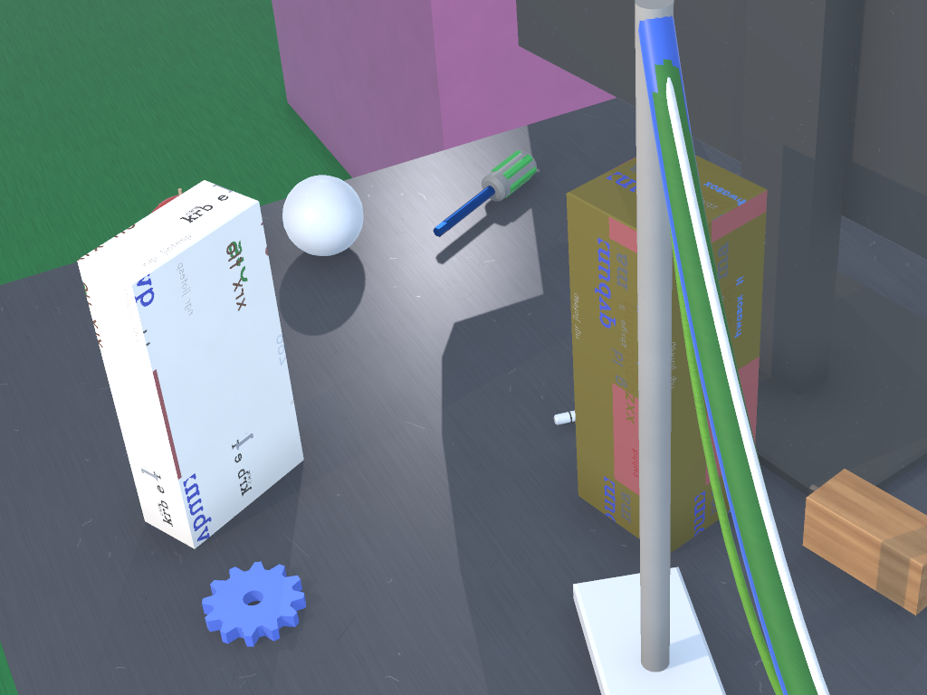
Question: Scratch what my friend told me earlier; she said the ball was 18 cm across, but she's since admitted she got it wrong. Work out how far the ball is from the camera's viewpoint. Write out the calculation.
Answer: Real span ≈ 5.5 cm
Opposite edges: (294, 187), (351, 244)
Span in pixels = sqrt((351 - 294)^2 + (244 - 187)^2) = 81 px
Focal length ≈ 1620 px
Distance = focal length * real span / span in pixels = 1620 * 5.5 / 81 = 110.0 cm
